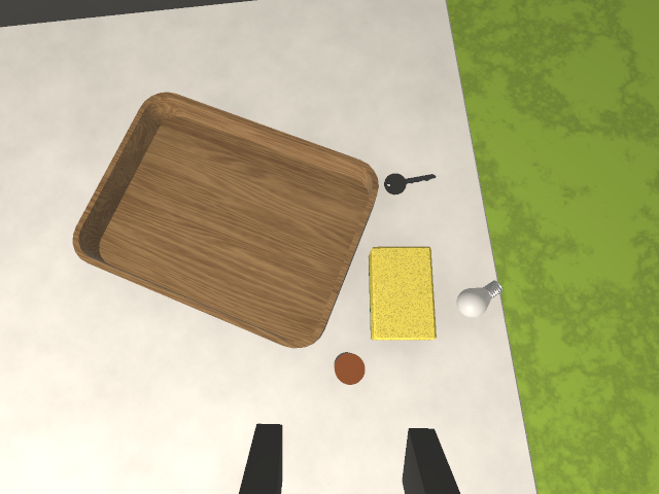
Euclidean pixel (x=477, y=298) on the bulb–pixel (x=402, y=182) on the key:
5.7 in
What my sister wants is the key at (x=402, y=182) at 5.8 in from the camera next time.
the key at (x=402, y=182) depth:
18.6 in
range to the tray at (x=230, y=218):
18.2 in
